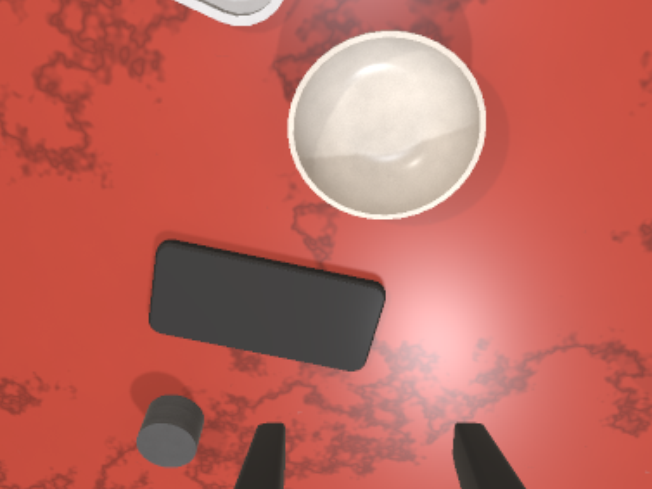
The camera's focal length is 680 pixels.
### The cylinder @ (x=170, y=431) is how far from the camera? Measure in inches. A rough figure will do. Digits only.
19

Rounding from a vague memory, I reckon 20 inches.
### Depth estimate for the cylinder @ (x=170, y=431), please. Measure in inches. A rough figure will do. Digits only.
19

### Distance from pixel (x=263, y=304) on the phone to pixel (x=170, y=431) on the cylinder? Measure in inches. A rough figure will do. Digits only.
5

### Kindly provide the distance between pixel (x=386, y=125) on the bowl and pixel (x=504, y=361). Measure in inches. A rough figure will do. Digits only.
8

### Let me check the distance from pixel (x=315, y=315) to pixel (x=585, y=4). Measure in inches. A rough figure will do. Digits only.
9

